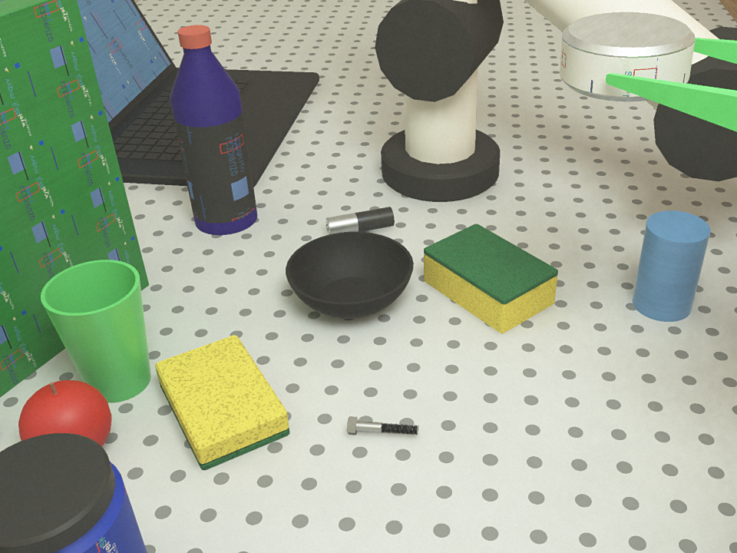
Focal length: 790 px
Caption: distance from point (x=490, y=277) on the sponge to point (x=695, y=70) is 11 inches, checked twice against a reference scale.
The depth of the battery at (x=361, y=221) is 36.4 inches.
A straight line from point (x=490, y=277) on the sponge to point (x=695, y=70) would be 11 inches long.
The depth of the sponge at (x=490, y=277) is 30.7 inches.
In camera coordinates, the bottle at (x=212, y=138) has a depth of 34.5 inches.
